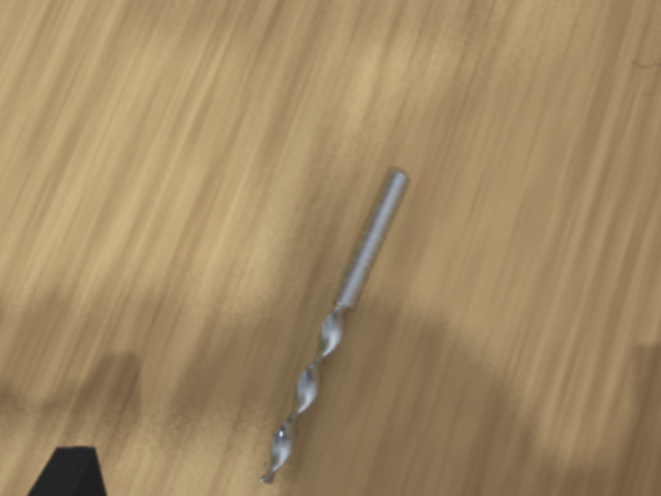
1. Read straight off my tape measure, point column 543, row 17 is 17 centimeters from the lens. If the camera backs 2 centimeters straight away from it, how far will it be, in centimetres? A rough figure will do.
19 centimeters
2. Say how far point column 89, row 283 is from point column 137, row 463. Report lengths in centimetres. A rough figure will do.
4 centimeters
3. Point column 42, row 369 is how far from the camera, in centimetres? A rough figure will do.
16 centimeters
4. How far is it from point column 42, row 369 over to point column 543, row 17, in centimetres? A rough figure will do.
12 centimeters
